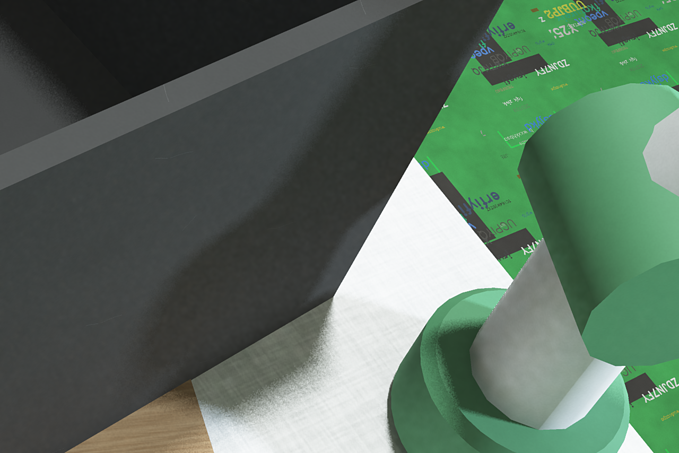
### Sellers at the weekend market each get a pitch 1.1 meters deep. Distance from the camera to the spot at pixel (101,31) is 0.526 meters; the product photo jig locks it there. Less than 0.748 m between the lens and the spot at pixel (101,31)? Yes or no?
yes

